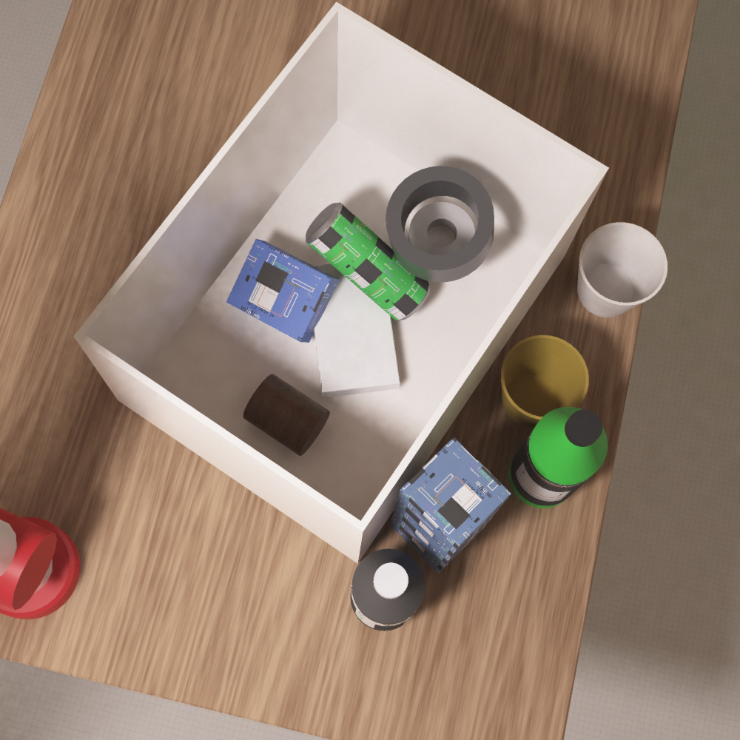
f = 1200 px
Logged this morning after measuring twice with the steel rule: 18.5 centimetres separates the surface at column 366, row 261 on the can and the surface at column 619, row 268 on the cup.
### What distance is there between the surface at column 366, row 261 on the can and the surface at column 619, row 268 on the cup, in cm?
18.5 centimeters

